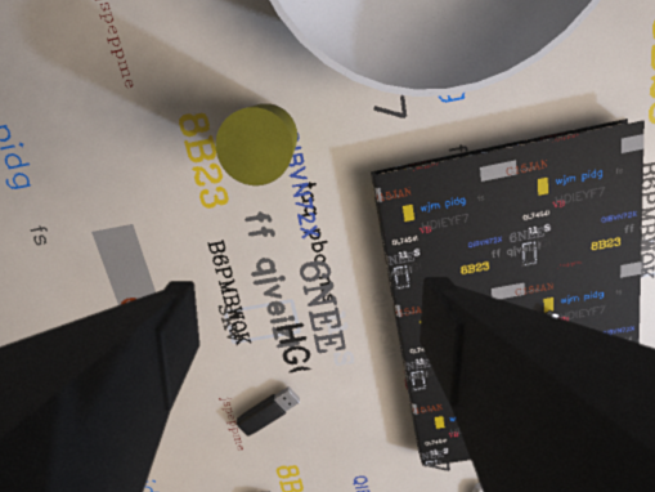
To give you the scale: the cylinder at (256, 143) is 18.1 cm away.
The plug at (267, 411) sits 28 cm from the camera.
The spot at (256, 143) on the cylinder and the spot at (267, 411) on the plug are 17.9 cm apart.
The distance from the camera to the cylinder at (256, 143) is 18.1 cm.
